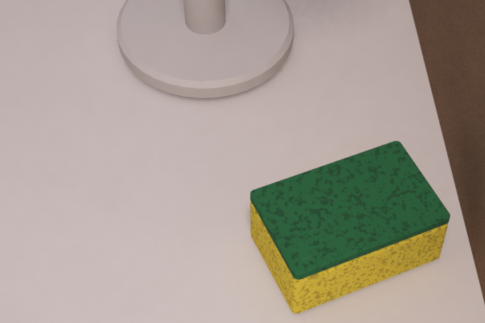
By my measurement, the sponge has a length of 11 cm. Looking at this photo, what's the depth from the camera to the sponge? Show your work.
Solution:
True size = 11.0 cm (your figure)
Opposite edges: (262, 256), (433, 190)
Size in the image = sqrt((433 - 262)^2 + (256 - 190)^2) = 183 px
Focal length ≈ 990 px
Depth = focal length * true size / size in the image = 990 * 11.0 / 183 = 59.5 cm
